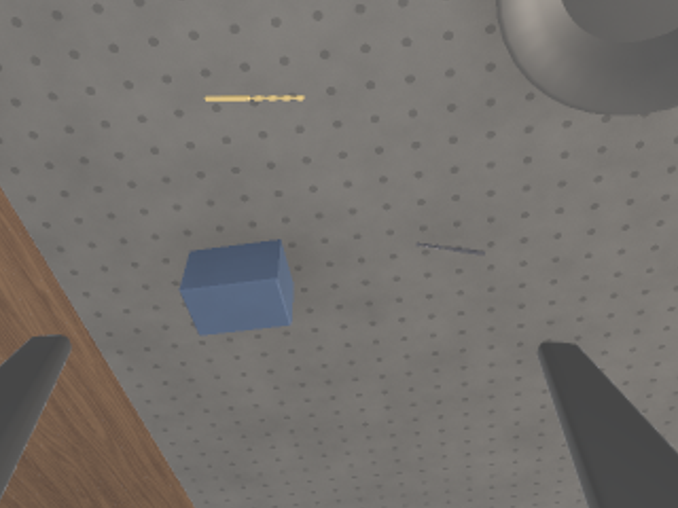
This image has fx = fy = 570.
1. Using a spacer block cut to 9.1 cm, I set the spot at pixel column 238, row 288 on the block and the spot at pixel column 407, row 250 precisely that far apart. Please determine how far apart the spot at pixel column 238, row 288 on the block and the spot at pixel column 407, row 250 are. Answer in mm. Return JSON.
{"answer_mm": 91}
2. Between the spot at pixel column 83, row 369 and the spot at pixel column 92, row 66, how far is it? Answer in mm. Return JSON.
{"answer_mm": 1225}
